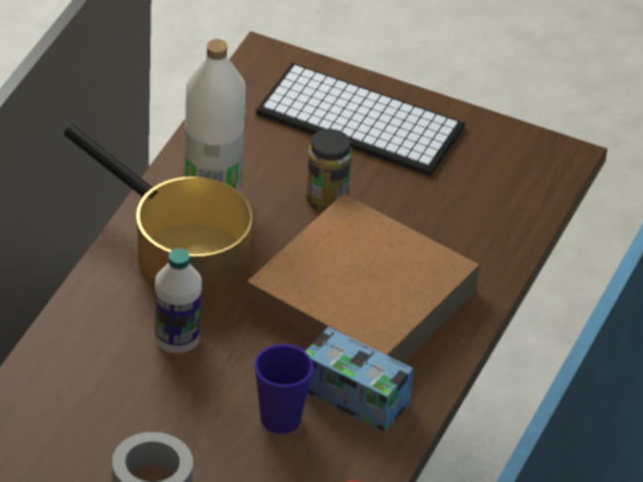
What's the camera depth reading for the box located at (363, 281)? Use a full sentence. The scene depth at the box located at (363, 281) is 4.82 m.
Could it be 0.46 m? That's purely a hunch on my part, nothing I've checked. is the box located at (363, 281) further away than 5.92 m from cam No
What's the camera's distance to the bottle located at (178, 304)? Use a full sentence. The bottle located at (178, 304) has a depth from the camera of 4.7 m.
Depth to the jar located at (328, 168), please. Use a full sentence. Measured from the camera, the jar located at (328, 168) is 4.93 m away.
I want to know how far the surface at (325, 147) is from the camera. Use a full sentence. The camera is separated from the surface at (325, 147) by 4.93 m.
